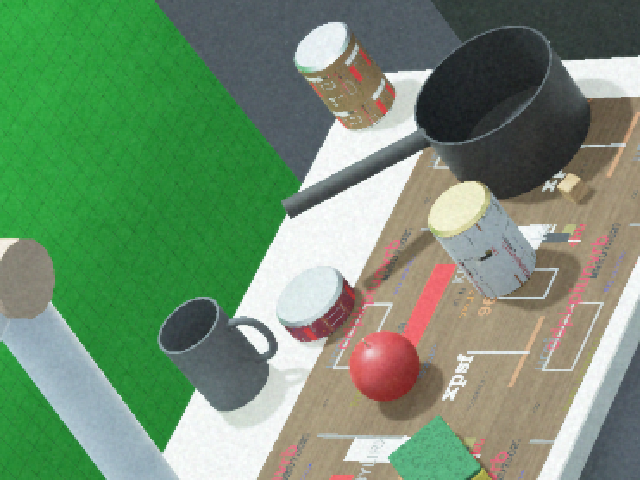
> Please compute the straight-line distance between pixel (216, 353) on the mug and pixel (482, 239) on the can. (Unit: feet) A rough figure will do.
1 foot
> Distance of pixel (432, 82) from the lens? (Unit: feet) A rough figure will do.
13 feet
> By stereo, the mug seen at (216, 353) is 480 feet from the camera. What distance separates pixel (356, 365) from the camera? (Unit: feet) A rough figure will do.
12 feet
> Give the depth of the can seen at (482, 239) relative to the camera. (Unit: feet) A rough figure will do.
12 feet
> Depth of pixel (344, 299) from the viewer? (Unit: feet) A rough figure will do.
12 feet
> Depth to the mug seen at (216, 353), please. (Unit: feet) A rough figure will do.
480 feet can't be right. It looks like about 12 feet.
